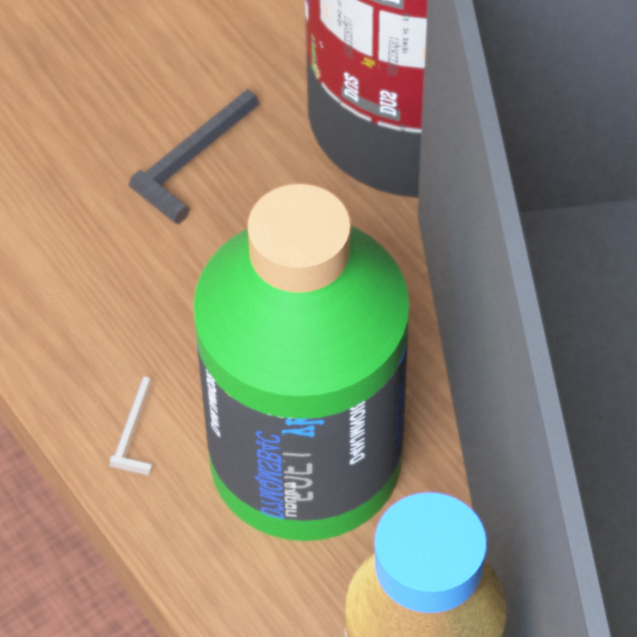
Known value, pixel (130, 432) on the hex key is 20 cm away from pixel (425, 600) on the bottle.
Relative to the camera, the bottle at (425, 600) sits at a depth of 61.2 cm.
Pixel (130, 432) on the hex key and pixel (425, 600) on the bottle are 20 cm apart.
